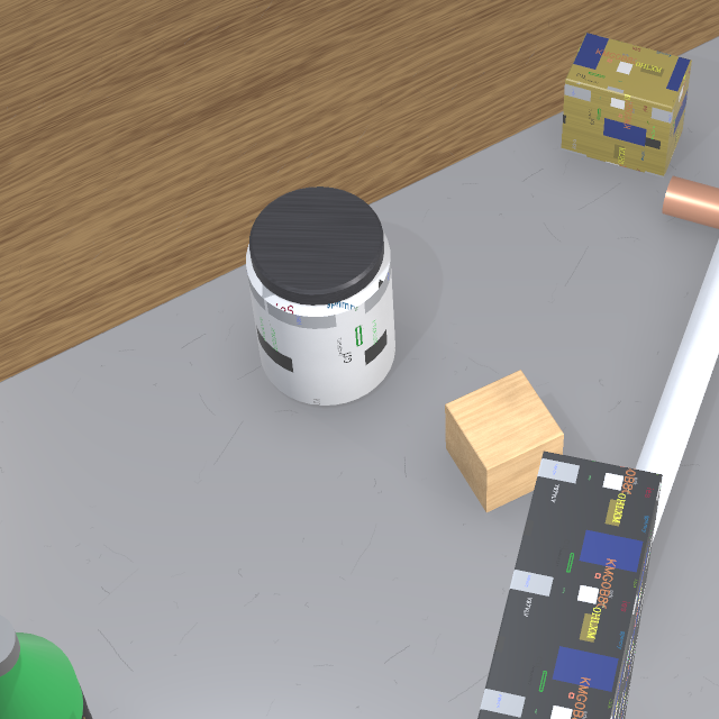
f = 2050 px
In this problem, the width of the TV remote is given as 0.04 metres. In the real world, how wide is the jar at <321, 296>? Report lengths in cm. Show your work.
Distance from the camera ≈ 124.3 cm
Edge pixels: (251, 299), (391, 292)
Span in pixels = √((391 − 251)² + (299 − 292)²) = 140 px
Physical span = distance from the camera × span in pixels / focal length = 124.3 × 140 / 2050 = 8.5 cm
